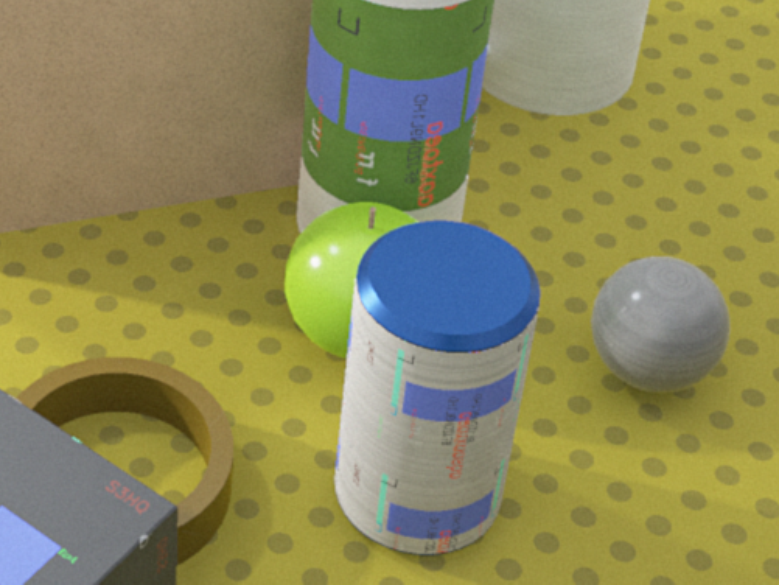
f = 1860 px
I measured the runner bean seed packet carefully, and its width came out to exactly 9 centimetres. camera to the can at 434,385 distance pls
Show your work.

Real size ≈ 6.4 cm
Edge pixels: (347, 371), (520, 404)
Size in the image = sqrt((520 - 347)^2 + (404 - 371)^2) = 176 px
Distance from the camera = focal length * real size / size in the image = 1860 * 6.4 / 176 = 67.6 cm
